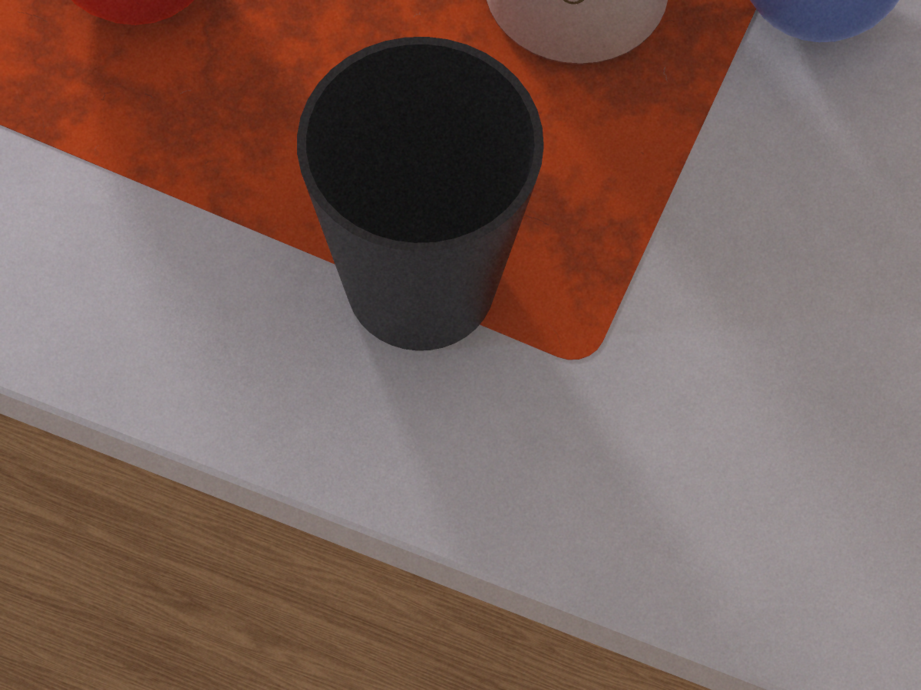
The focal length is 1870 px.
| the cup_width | 0.08 m |
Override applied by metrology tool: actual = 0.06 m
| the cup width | 0.06 m |
